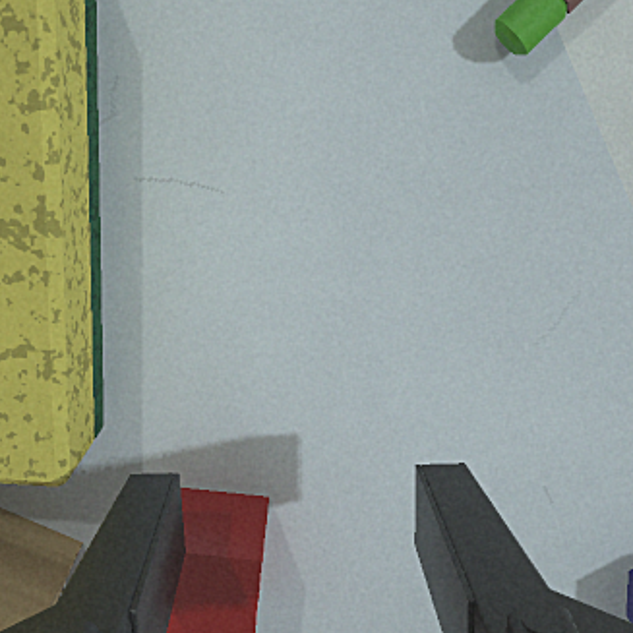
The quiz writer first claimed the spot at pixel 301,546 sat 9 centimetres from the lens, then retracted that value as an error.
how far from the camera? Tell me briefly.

The camera sees the spot at pixel 301,546 at a depth of 16 centimetres.

